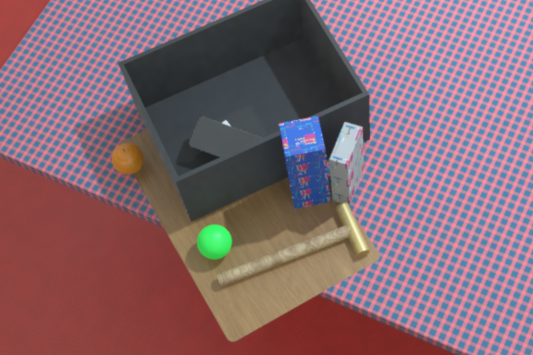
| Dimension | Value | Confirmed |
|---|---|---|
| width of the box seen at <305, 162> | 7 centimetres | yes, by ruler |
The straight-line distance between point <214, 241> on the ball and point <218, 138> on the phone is 22 centimetres.
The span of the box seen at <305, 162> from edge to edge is 7 centimetres.
